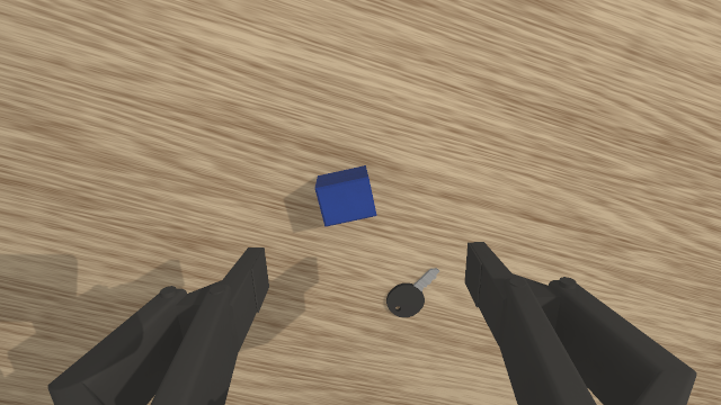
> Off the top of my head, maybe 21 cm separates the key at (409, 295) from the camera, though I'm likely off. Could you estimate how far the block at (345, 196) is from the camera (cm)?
20.6 cm or so.
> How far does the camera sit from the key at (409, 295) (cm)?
Approximately 25.8 cm.
